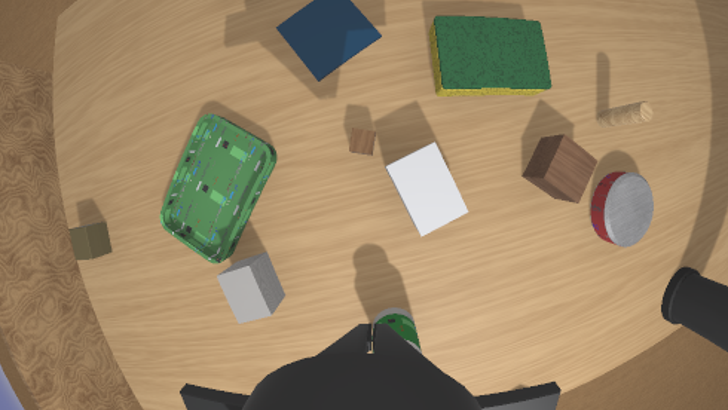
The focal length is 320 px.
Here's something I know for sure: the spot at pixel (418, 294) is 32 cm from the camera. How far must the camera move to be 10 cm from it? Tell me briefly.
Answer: It works out to 22 cm.
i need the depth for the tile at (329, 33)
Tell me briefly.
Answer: It's 28.8 cm away.
